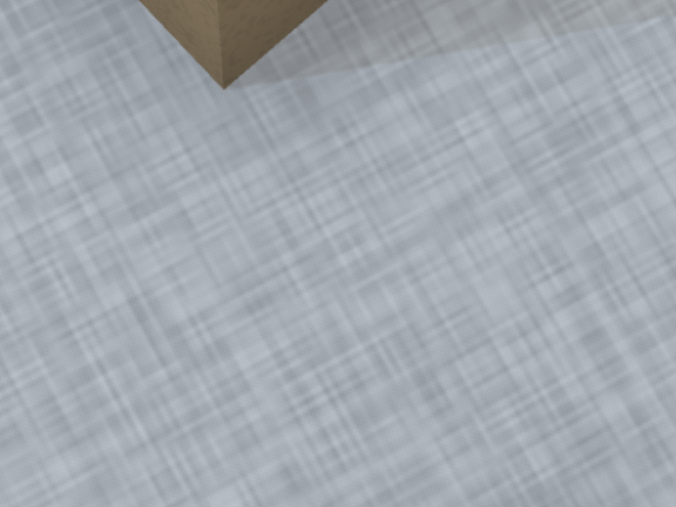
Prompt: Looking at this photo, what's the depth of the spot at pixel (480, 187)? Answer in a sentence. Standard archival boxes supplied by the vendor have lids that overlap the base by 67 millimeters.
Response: The range from the camera to the spot at pixel (480, 187) is 523 millimeters.

